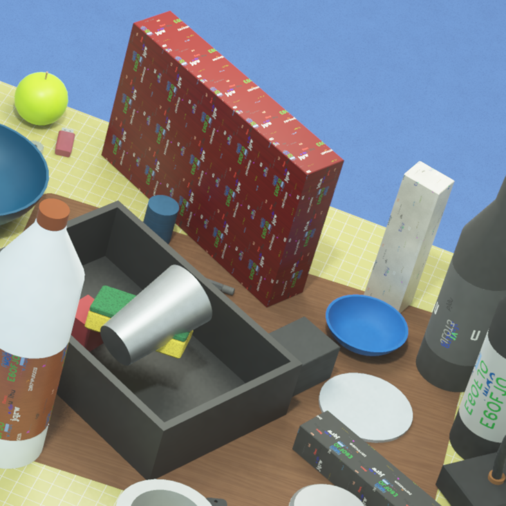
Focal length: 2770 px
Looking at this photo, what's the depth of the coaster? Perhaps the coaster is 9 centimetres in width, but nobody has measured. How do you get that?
True span ≈ 10.2 cm
Edge pixels: (329, 380), (406, 431)
Apparent span = √((406 - 329)² + (431 - 380)²) = 92 px
Depth = focal length · true span / apparent span = 2770 · 10.2 / 92 = 307.1 cm
